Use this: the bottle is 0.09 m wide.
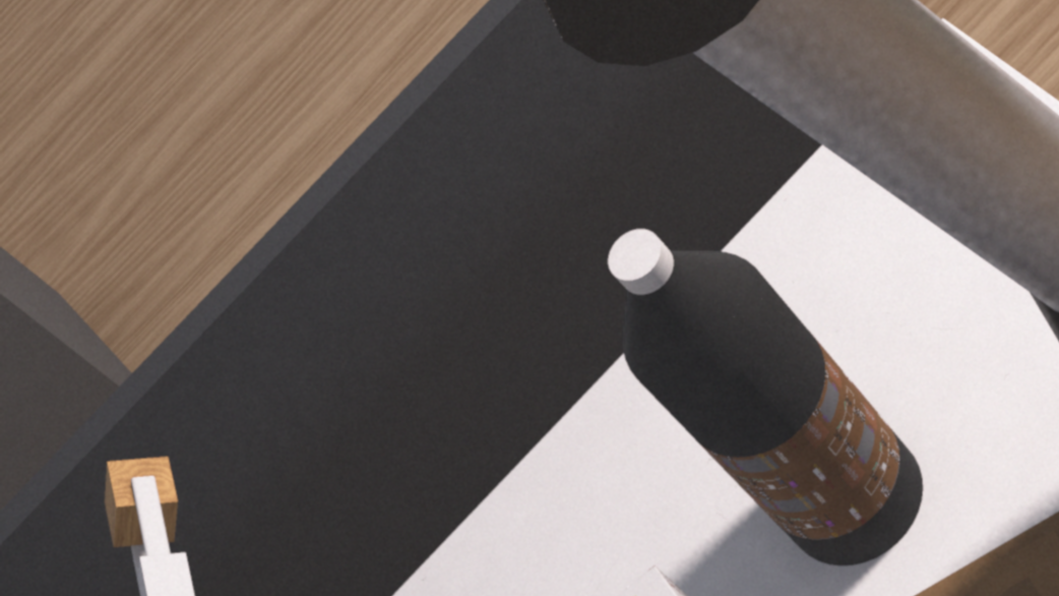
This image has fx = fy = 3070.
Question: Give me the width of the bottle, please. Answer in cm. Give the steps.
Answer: Physical size = 9.0 cm (given)
No estimate is needed, so the answer is 9.0 cm.
